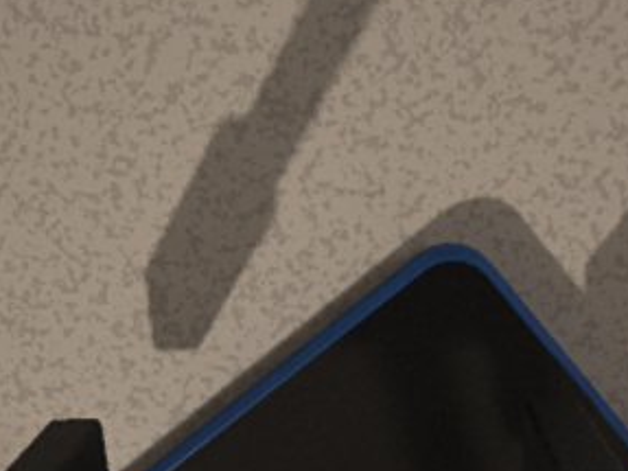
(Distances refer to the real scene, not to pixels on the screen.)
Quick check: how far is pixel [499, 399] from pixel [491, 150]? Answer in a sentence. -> The distance from pixel [499, 399] to pixel [491, 150] is 4.9 centimetres.
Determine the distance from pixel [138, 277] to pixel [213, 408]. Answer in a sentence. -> Measured point to point, pixel [138, 277] and pixel [213, 408] are 3.2 centimetres apart.
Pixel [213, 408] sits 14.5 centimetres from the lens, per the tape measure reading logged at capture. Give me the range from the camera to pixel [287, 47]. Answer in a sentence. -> Along the camera's viewing axis, pixel [287, 47] is 12.9 centimetres out.
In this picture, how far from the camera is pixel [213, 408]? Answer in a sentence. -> The range from the camera to pixel [213, 408] is 14.5 centimetres.
